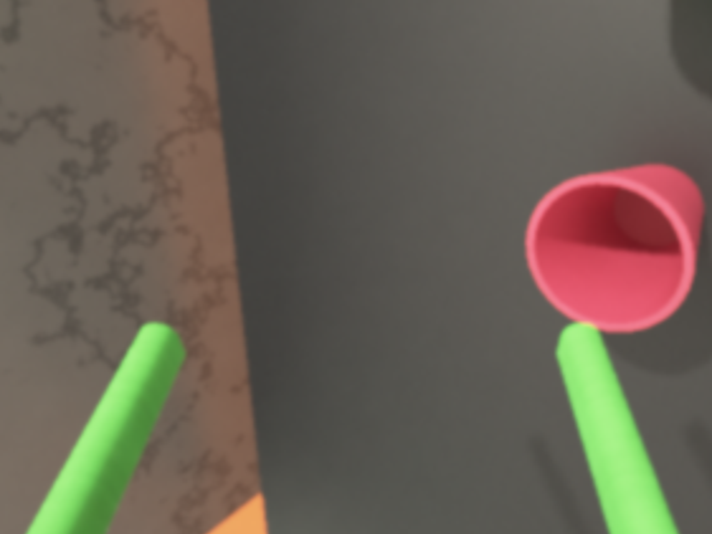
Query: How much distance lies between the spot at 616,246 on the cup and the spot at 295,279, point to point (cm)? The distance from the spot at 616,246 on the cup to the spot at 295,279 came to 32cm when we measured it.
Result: 32cm.
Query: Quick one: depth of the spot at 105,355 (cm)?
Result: 60.9cm.
